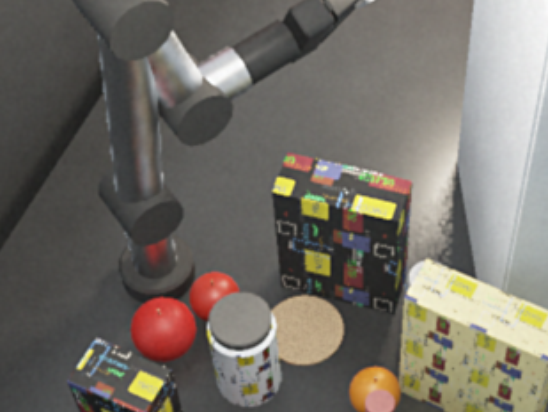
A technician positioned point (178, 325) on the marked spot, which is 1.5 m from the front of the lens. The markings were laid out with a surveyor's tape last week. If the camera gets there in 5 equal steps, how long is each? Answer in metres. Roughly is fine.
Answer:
0.3 m
